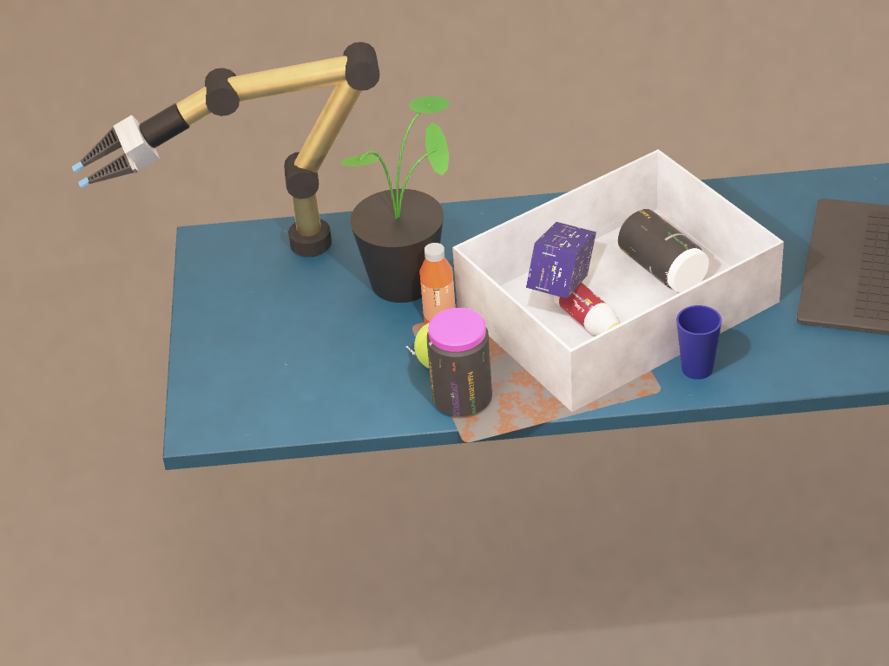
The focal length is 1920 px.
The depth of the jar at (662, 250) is 2.96 m.
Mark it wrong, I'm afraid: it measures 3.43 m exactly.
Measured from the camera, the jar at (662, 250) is 3.43 m away.
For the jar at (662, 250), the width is 0.09 m.
